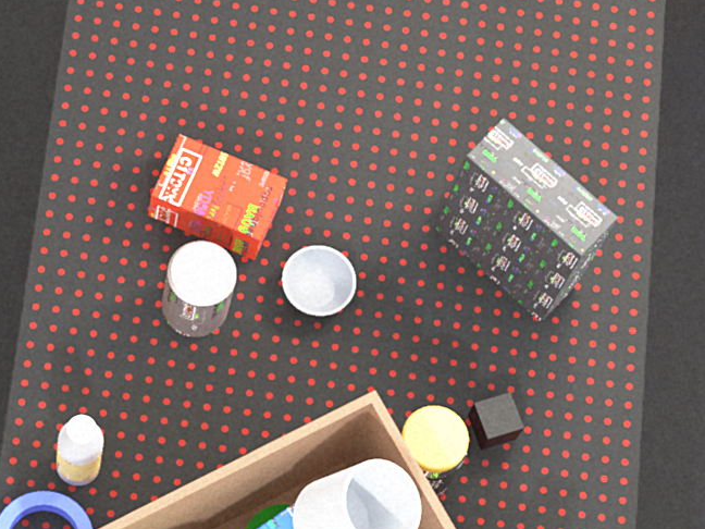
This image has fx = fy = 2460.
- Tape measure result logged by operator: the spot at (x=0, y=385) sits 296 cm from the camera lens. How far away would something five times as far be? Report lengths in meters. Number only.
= 14.8
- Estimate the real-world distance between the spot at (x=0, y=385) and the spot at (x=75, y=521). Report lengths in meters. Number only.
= 0.74
